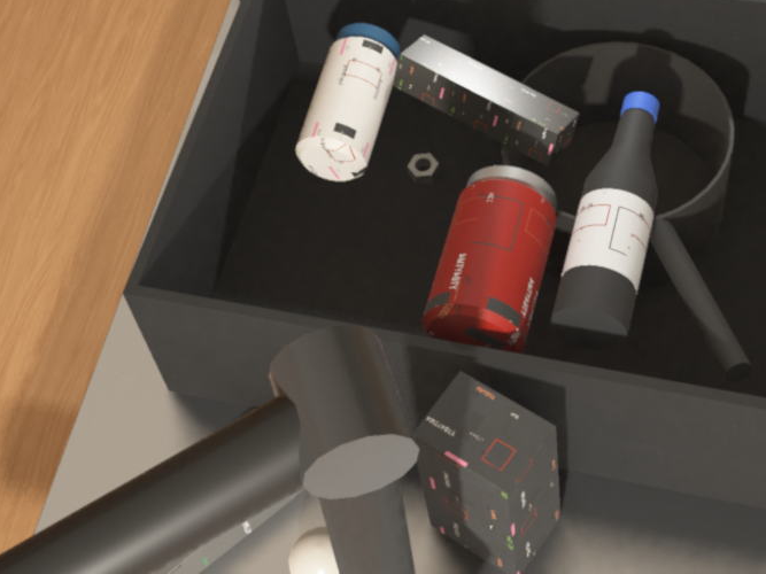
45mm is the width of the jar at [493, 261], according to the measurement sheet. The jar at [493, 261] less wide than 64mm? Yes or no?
Yes
